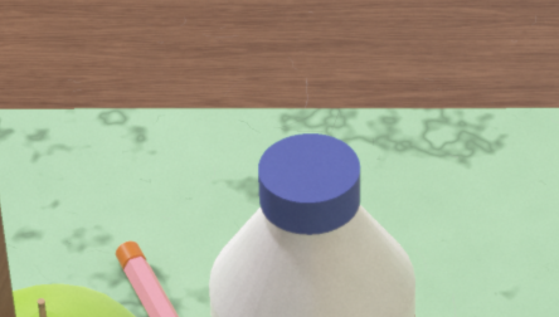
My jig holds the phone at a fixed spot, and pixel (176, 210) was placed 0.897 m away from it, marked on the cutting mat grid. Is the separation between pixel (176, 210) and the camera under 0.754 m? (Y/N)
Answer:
N
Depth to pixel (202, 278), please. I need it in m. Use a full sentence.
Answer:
Relative to the camera, pixel (202, 278) sits at a depth of 0.872 m.
